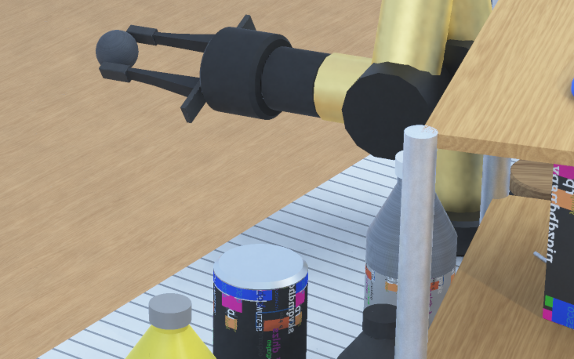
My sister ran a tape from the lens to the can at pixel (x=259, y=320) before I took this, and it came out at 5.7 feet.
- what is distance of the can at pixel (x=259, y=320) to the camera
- 5.7 feet.
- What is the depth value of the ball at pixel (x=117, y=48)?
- 6.8 feet.
